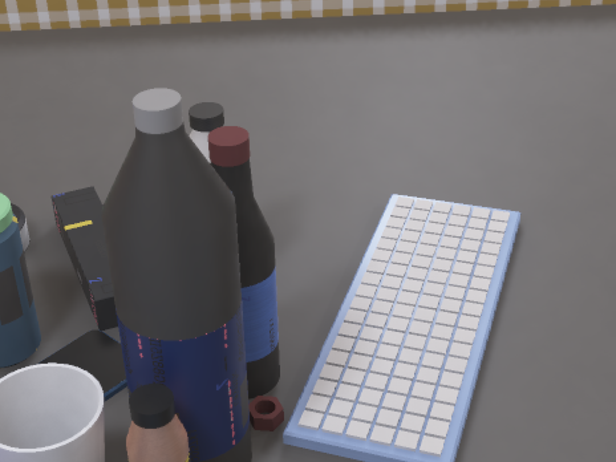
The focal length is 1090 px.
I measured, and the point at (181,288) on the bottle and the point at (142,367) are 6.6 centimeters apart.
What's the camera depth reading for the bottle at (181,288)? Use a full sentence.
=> Measured from the camera, the bottle at (181,288) is 58.1 centimeters away.
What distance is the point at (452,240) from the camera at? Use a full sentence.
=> Relative to the camera, the point at (452,240) sits at a depth of 87.5 centimeters.
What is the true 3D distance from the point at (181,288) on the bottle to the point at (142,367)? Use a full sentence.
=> In the real scene, the point at (181,288) on the bottle and the point at (142,367) are separated by 6.6 centimeters, point to point.
